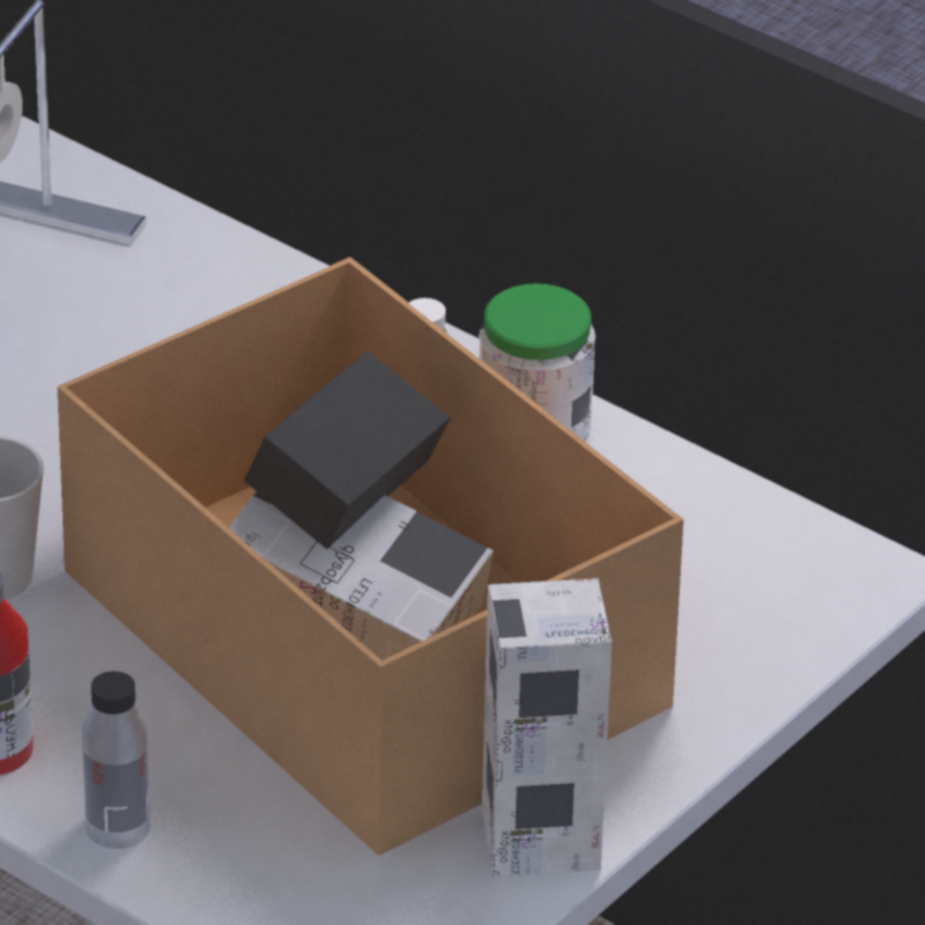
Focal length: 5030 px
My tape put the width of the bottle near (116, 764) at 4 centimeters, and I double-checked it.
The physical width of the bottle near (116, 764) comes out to 4 centimeters.
